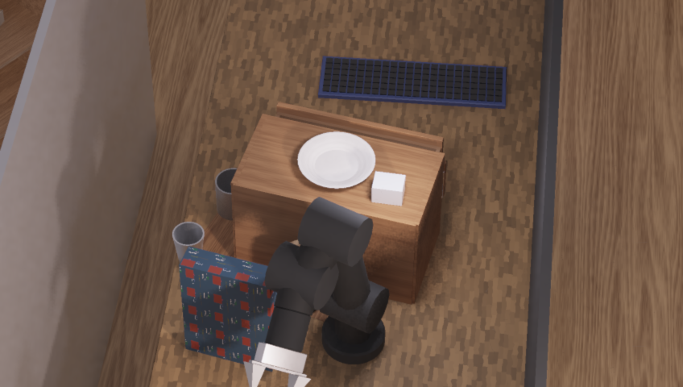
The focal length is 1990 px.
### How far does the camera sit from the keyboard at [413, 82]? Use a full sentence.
The distance between the lens and the keyboard at [413, 82] is 15.2 feet.

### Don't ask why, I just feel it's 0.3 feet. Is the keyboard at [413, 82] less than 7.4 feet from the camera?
No

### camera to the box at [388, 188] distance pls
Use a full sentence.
Measured from the camera, the box at [388, 188] is 13.2 feet away.

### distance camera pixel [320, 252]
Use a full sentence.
Pixel [320, 252] sits 12.4 feet from the camera.

